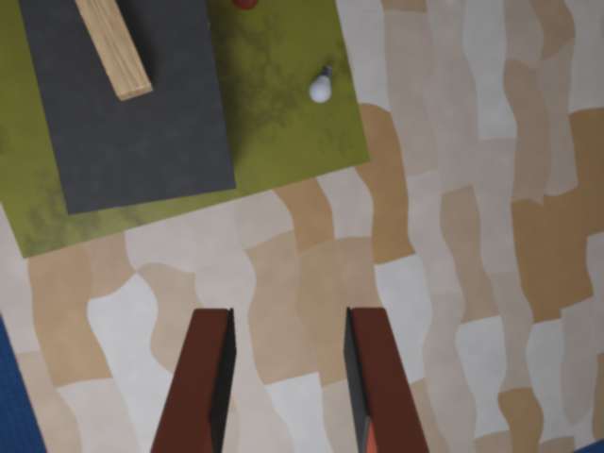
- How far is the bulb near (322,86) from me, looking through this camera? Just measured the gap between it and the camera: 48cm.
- 48cm
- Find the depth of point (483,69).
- Around 55.6cm
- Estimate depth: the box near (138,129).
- Around 38.3cm
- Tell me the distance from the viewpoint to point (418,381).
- Around 59.3cm
